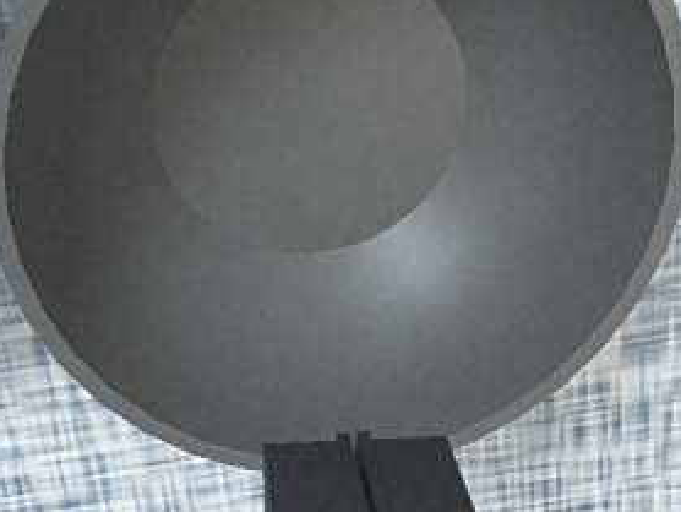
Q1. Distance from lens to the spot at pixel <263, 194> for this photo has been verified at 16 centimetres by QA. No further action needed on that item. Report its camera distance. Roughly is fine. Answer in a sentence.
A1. Relative to the camera, the spot at pixel <263, 194> sits at a depth of 16 centimetres.

